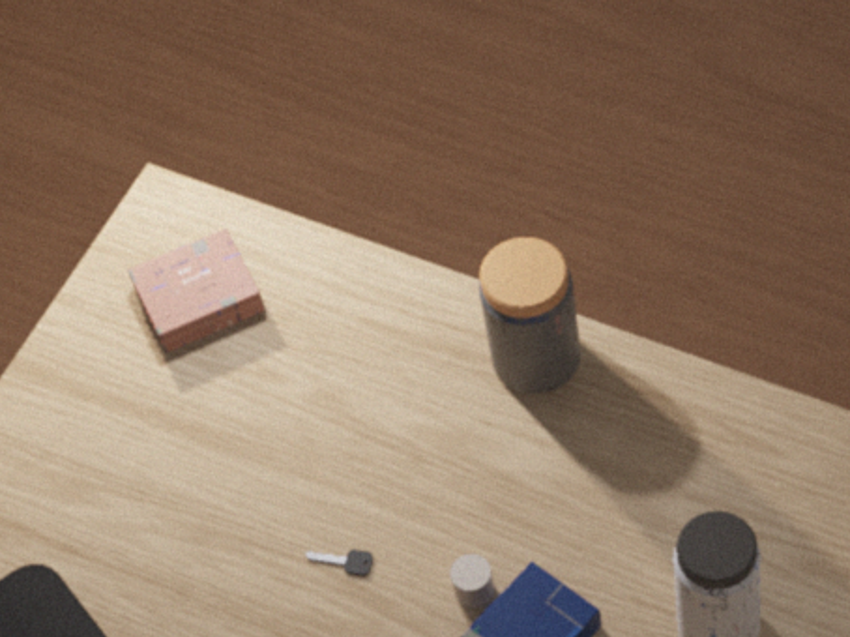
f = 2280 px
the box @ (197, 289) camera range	1.88 m
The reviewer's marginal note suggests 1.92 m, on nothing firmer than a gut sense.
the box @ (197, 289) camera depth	1.88 m
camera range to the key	1.77 m
